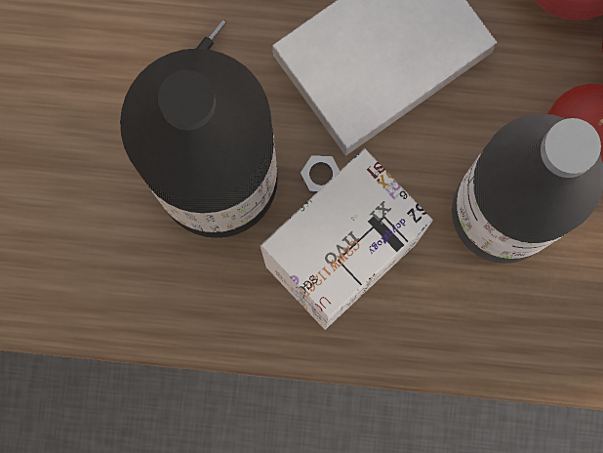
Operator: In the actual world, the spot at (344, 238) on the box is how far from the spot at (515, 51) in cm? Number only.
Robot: 26
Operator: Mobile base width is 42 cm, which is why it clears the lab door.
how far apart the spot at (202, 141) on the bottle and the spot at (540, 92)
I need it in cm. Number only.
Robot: 36.9
